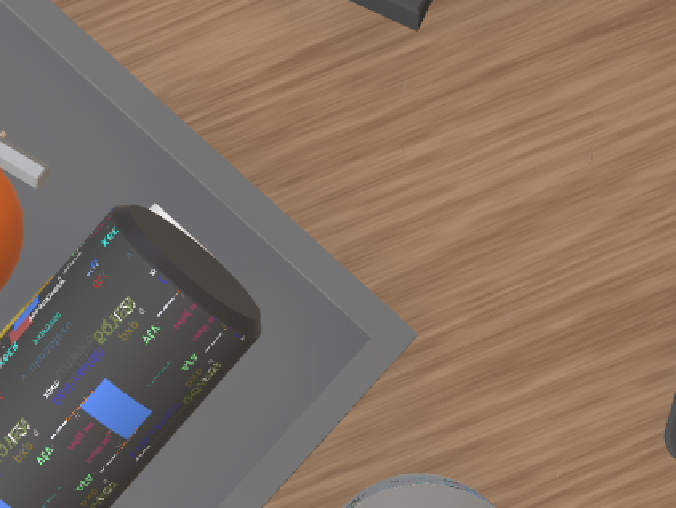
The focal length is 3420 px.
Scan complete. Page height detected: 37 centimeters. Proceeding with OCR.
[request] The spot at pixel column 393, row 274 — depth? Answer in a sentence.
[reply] The spot at pixel column 393, row 274 has a depth from the camera of 126 centimeters.
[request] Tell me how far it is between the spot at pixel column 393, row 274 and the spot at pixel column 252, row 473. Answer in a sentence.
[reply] The spot at pixel column 393, row 274 and the spot at pixel column 252, row 473 are 11 centimeters apart.
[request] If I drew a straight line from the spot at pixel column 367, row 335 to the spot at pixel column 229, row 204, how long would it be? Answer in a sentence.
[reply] The distance from the spot at pixel column 367, row 335 to the spot at pixel column 229, row 204 is 10 centimeters.
